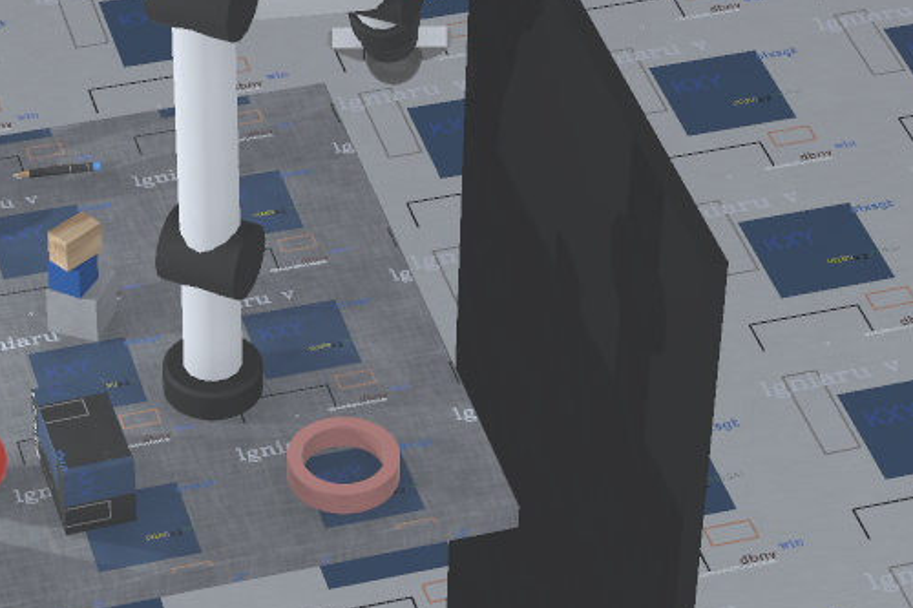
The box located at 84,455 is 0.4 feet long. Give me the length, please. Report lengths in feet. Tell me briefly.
Using the given value, 0.4 feet.
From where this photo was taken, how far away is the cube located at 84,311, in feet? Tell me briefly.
The depth is 10 feet.
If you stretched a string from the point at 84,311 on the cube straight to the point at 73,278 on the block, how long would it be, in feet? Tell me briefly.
It comes to 0.1 feet.
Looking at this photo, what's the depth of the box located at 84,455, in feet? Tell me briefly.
It's 9.4 feet away.
